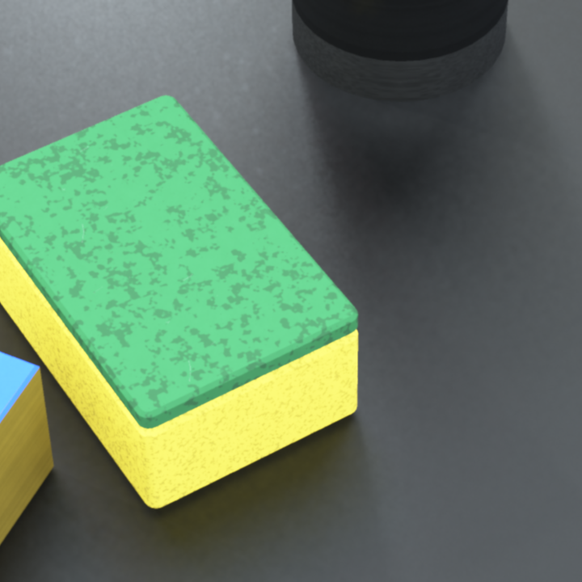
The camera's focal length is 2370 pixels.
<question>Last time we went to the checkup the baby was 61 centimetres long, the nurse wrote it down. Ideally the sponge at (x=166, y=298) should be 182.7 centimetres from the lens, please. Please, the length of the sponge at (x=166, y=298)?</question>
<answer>9.6 centimetres</answer>
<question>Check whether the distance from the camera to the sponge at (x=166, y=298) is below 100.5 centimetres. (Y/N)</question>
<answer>Y</answer>
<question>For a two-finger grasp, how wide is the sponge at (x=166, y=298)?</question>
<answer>6.7 centimetres</answer>
